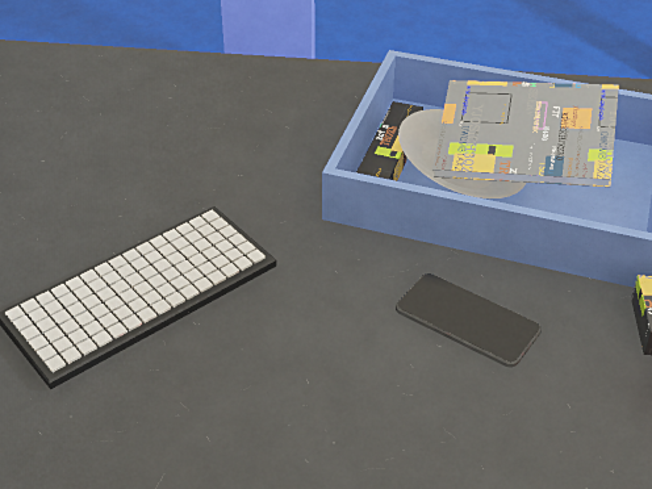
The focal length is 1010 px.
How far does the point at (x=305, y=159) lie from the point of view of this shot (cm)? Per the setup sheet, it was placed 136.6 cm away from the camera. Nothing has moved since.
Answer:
136.6 cm.
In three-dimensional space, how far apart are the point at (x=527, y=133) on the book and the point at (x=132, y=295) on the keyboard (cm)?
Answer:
About 52.2 cm.
